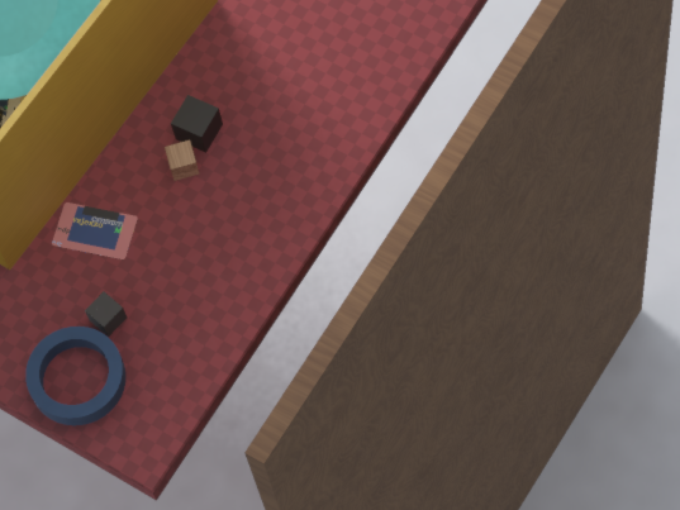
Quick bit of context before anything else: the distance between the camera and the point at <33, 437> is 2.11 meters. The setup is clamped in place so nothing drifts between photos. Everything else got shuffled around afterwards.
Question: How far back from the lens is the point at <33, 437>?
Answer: 2.11 meters.

